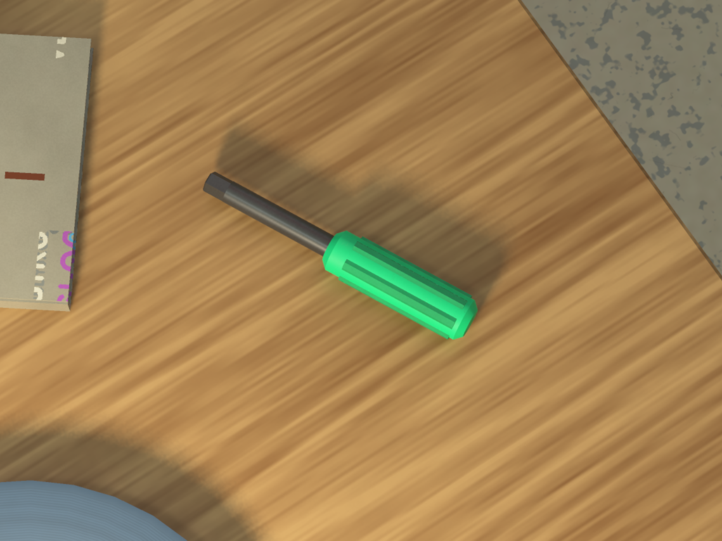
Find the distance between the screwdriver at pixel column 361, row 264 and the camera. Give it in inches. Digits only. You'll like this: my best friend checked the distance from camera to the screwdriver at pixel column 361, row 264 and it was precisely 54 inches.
54
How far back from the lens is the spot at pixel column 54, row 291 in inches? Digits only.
54.1
